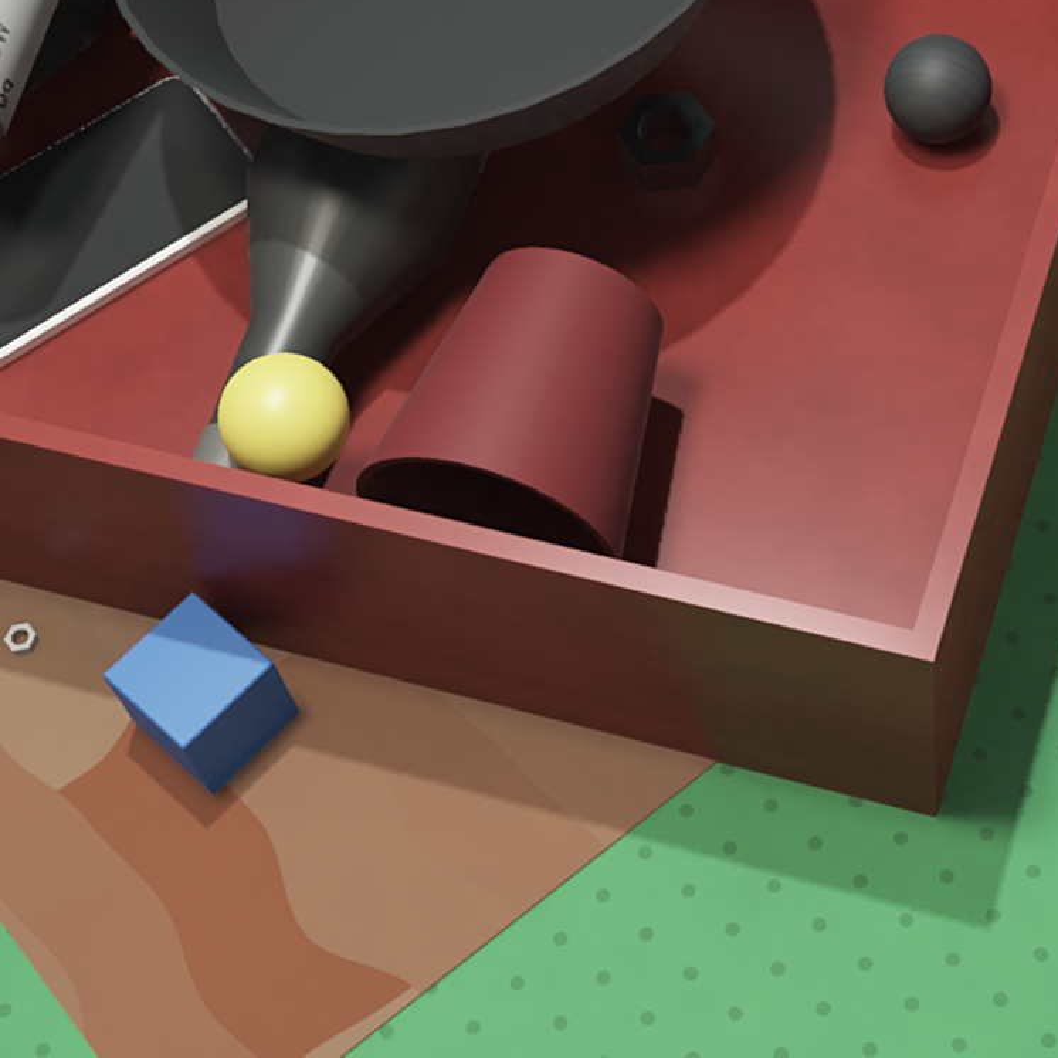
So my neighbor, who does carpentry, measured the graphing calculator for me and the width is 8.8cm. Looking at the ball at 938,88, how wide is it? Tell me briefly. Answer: Approximately 3.9cm.
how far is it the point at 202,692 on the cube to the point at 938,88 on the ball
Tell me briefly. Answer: Roughly 33.9cm.
